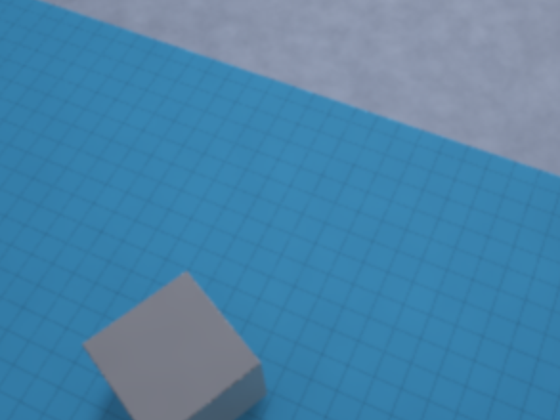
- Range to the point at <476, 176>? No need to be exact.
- 21 cm
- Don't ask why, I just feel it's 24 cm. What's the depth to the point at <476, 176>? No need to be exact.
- 21 cm
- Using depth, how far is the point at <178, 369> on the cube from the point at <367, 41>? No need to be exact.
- 147 cm
